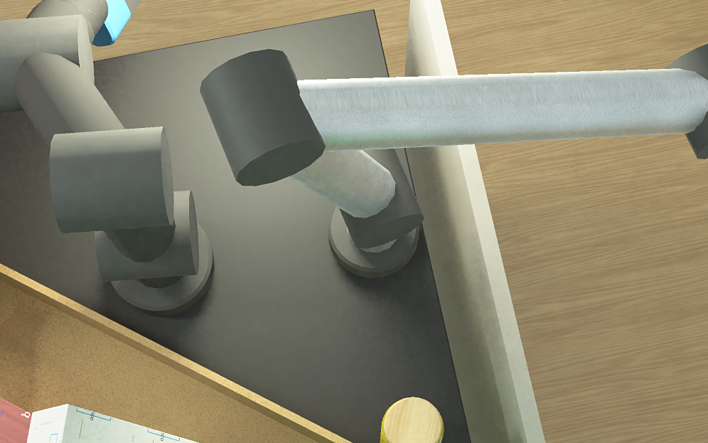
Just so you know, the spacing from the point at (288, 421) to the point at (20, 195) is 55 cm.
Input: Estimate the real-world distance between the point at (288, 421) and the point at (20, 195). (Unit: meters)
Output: The stated value is 0.55 meters.
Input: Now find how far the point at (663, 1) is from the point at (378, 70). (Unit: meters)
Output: 1.47 meters
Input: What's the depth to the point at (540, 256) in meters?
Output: The depth is 3.35 meters.
